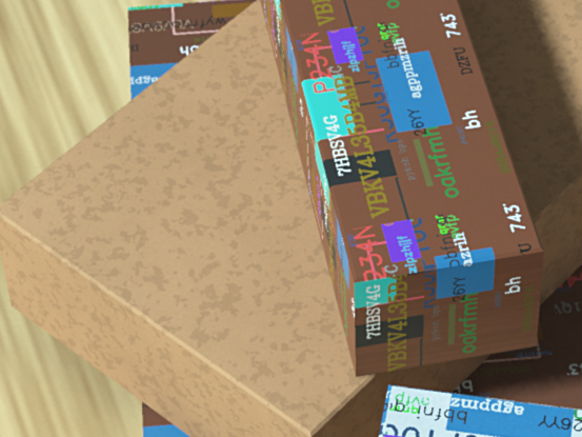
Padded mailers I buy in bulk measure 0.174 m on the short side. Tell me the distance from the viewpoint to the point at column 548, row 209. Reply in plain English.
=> Measured from the camera, the point at column 548, row 209 is 0.619 m away.
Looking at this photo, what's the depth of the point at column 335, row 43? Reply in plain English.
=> The point at column 335, row 43 is at a depth of 0.606 m.
